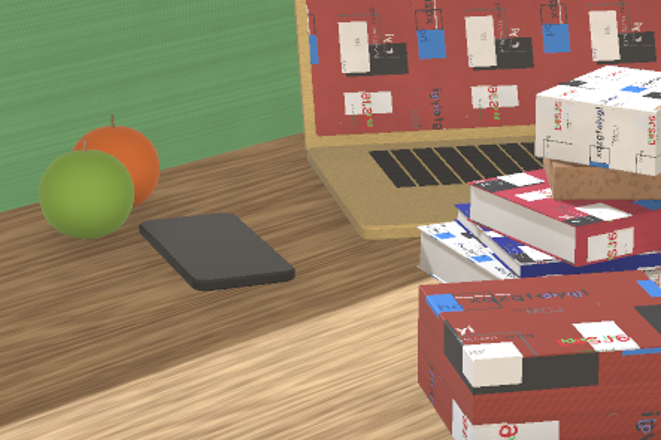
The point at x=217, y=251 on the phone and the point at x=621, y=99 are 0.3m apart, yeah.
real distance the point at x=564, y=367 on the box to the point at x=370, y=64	0.7m
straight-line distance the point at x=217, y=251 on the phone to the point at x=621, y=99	0.3m
